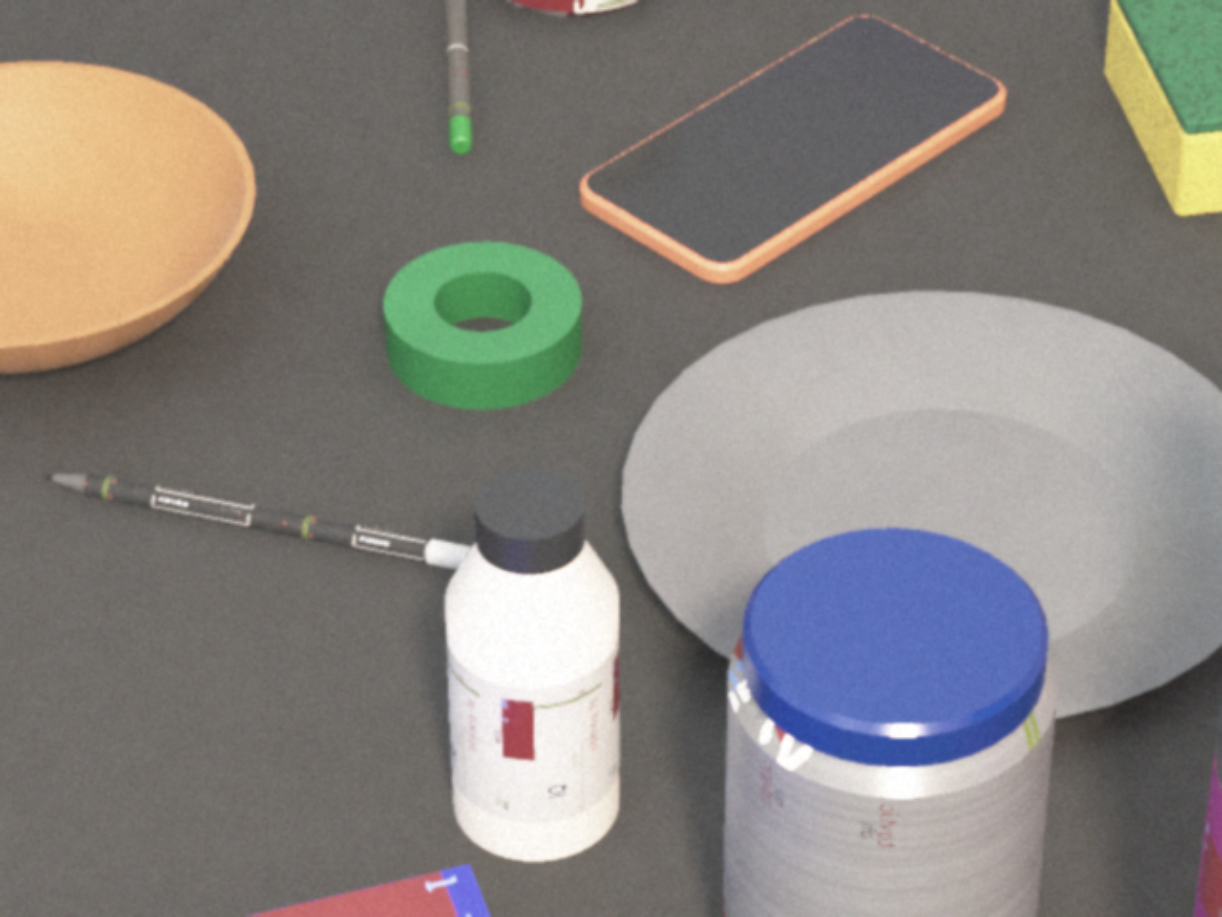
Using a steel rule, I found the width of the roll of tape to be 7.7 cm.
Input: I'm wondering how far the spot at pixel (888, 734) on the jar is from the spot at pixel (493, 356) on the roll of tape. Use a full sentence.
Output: Going straight from the spot at pixel (493, 356) on the roll of tape to the spot at pixel (888, 734) on the jar covers 40.6 cm.
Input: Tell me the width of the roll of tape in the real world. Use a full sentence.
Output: The physical width of the roll of tape comes out to 7.7 cm.
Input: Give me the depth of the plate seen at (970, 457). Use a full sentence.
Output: The plate seen at (970, 457) is at a depth of 156.7 cm.
